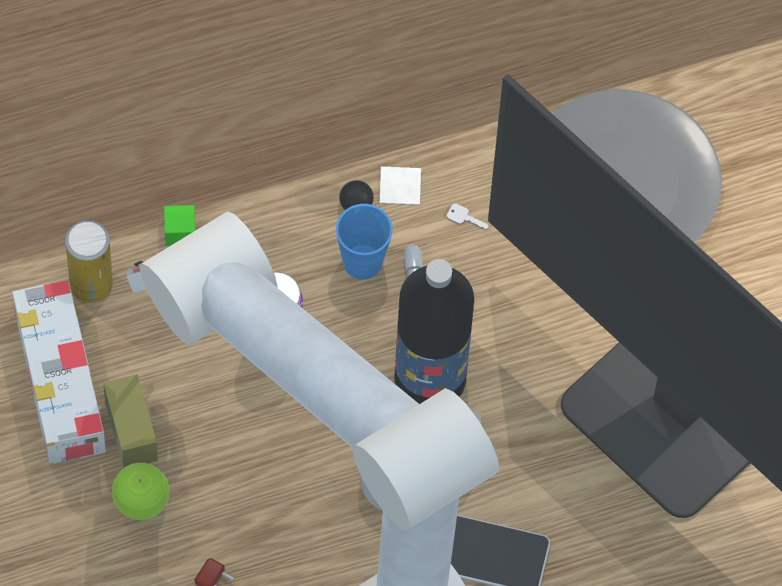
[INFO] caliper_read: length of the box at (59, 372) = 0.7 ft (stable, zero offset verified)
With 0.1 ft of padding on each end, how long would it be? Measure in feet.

0.9

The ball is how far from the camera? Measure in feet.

17.7

